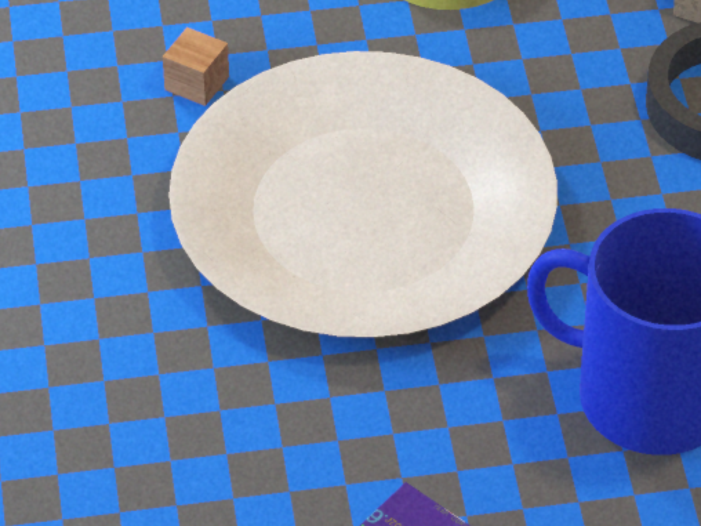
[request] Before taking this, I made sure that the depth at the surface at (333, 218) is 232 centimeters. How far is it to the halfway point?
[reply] Going by the figure you gave, it's 116 centimeters.
